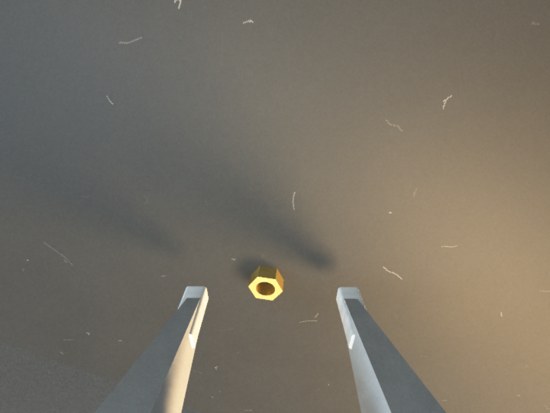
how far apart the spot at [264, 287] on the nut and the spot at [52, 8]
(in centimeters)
14.5

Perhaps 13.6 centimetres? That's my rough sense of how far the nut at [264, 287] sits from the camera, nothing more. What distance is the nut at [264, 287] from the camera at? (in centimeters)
14.2

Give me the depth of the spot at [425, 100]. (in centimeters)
9.1

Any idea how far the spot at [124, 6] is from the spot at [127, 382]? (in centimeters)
12.2

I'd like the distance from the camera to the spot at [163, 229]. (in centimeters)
13.3

